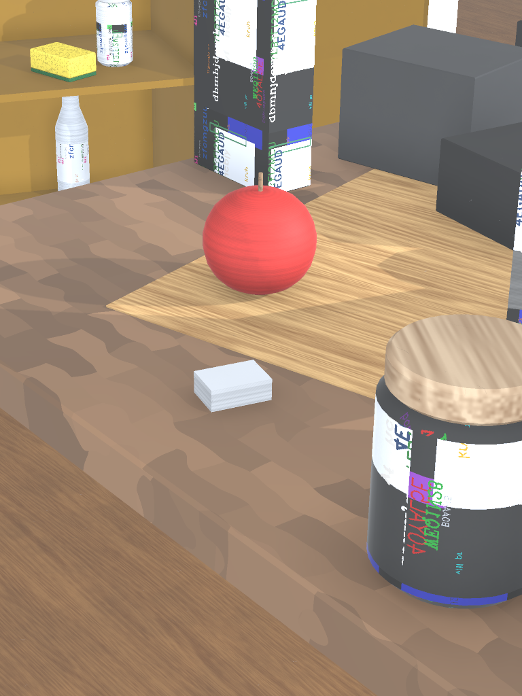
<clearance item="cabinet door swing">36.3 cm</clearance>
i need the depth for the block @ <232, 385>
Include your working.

True size ≈ 3.7 cm
Opposite edges: (195, 393), (271, 378)
Size in pixels = √((271 − 195)² + (393 − 378)²) = 77 px
Focal length ≈ 1490 px
Distance = focal length × true size / size in pixels = 1490 × 3.7 / 77 = 71.6 cm
